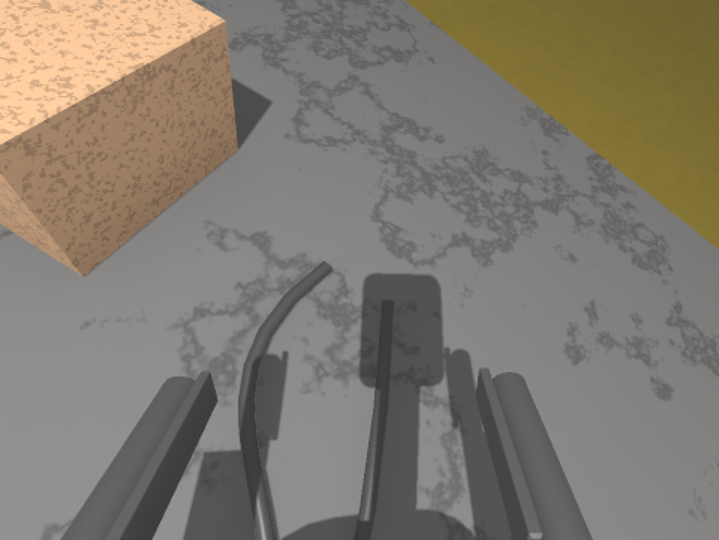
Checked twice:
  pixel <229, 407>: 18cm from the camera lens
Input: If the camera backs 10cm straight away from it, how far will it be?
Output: It works out to 28cm.
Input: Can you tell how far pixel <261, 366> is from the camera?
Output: Depth: 19cm.
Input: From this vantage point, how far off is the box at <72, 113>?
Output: Depth: 14.8cm.
